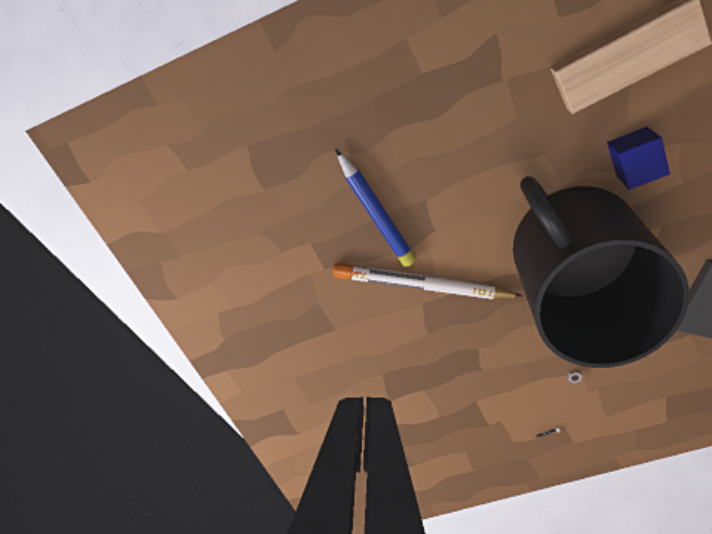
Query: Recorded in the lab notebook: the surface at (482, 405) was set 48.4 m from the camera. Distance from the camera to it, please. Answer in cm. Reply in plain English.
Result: I think there's been a mix-up: it looks like 48.4 cm, not 48.4 m.
